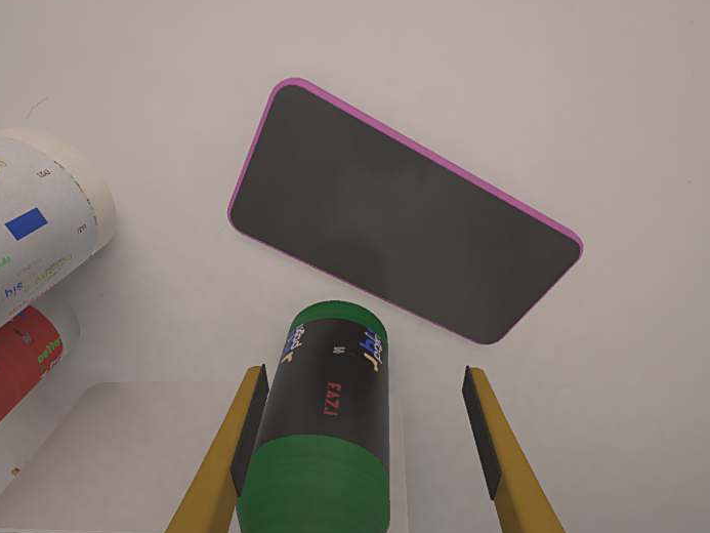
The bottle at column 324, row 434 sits 14.4 centimeters from the camera.
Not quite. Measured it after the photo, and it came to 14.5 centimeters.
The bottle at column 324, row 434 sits 14.5 centimeters from the camera.
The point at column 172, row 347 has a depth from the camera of 24.2 centimeters.
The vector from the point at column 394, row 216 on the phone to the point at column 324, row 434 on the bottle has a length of 9.5 centimeters.
